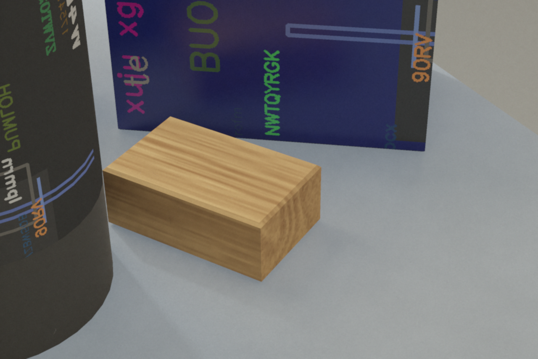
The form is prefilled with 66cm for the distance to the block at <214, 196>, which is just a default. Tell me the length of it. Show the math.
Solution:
Distance ≈ 40.5 cm
Opposite edges: (119, 157), (308, 231)
Span in pixels = √((308 − 119)² + (231 − 157)²) = 203 px
Focal length ≈ 1110 px
True span = distance × span in pixels ÷ focal length = 40.5 × 203 ÷ 1110 = 7.4 cm
